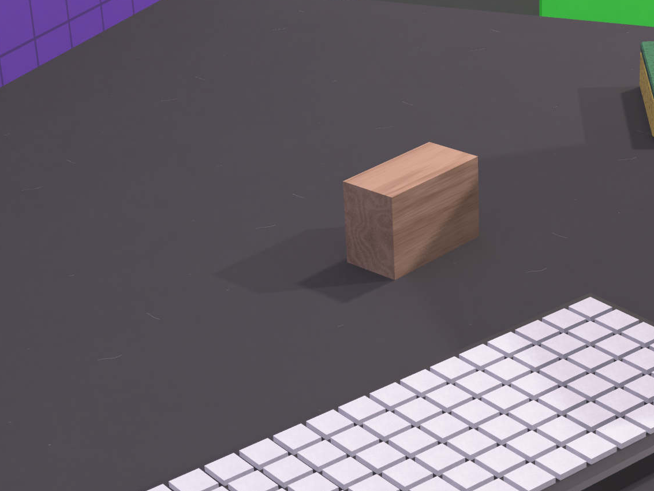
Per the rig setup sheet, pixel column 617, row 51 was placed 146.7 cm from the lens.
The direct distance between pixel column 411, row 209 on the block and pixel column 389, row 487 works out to 28.5 cm.
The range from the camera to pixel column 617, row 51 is 146.7 cm.
